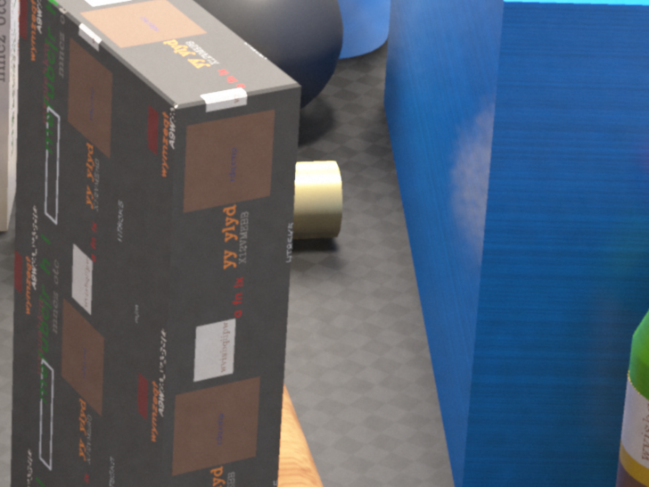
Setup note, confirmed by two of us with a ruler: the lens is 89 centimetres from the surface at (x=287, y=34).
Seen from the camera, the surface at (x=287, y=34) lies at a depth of 89 centimetres.
